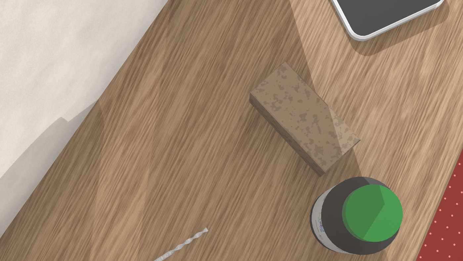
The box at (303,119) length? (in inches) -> 2.9
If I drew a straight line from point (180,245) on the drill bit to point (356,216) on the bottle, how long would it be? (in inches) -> 6.1
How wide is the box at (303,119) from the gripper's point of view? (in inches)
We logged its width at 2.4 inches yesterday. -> 2.4
